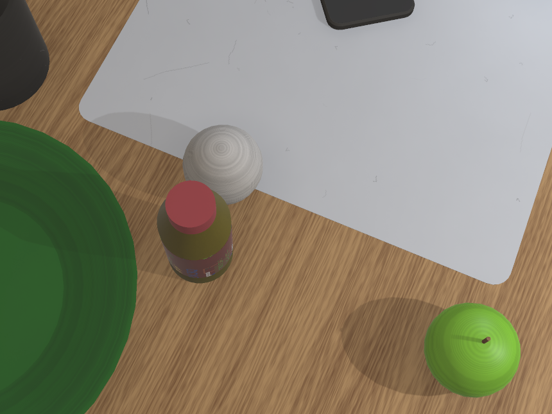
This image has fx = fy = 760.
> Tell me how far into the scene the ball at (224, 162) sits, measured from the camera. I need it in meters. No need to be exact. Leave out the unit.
0.5
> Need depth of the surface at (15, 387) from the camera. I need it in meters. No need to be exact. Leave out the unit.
0.5
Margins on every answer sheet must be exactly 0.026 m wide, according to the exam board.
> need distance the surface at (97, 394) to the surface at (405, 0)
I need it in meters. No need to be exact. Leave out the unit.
0.38
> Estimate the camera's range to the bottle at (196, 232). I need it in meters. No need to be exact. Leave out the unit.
0.45
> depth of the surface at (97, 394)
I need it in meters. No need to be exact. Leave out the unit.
0.48
